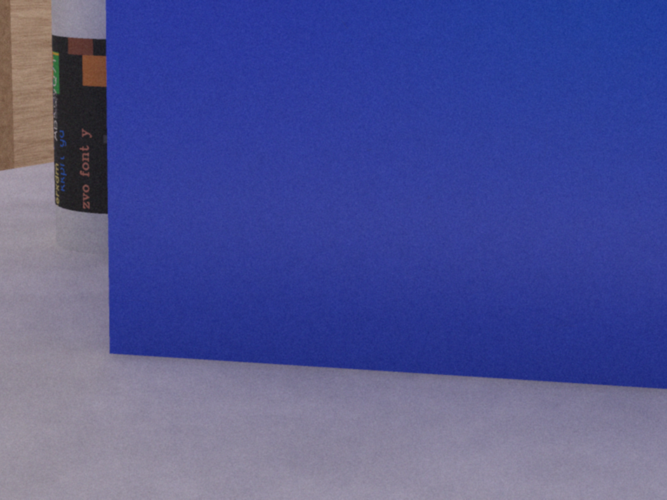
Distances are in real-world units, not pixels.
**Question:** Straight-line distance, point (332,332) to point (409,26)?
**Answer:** 0.083 m.

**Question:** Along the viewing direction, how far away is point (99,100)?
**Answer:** 0.491 m.

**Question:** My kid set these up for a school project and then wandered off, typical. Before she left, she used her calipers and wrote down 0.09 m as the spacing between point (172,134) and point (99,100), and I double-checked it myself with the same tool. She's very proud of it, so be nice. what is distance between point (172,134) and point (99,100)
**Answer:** 0.09 m.

